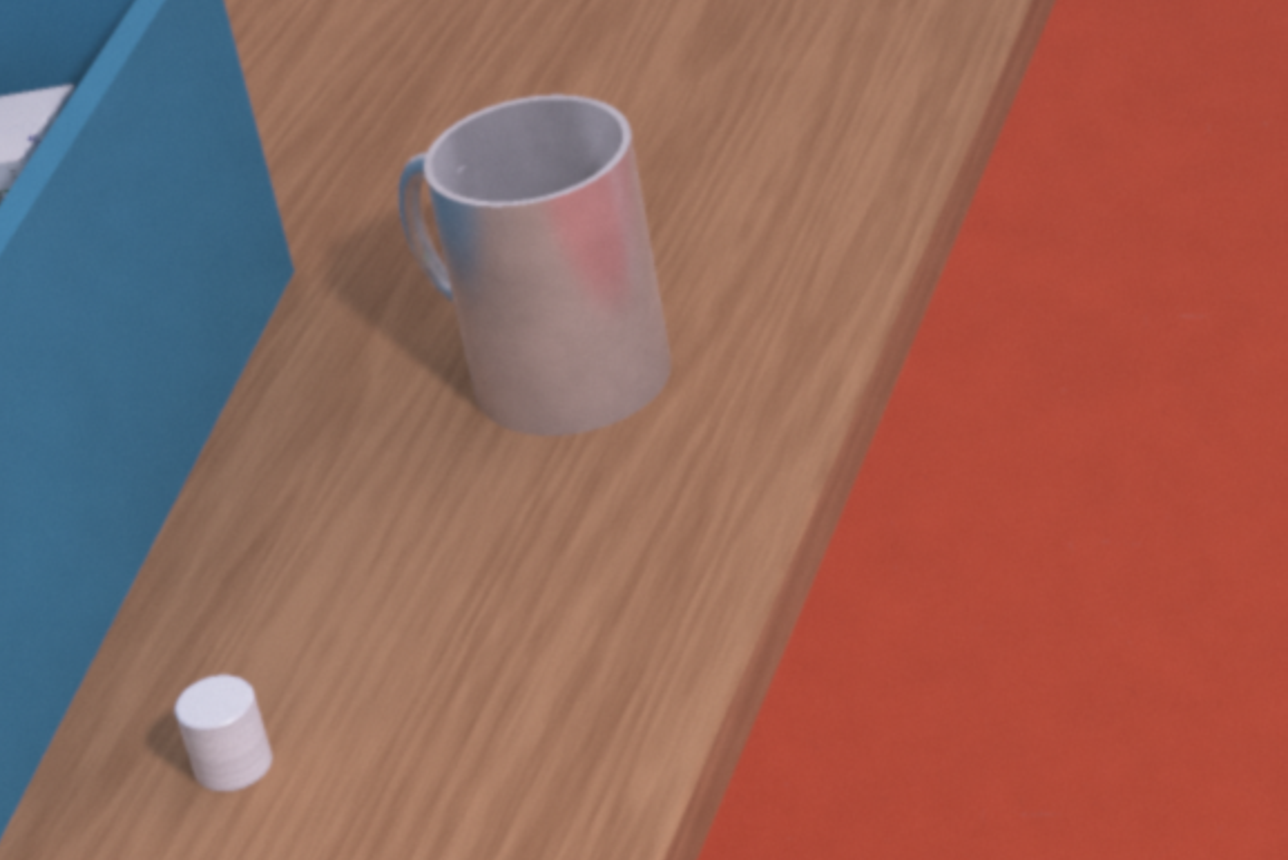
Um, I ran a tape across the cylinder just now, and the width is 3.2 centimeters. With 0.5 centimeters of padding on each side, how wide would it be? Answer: It works out to 4.2 centimeters.
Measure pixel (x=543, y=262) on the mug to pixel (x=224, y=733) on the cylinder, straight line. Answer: Straight line: 26.3 centimeters.
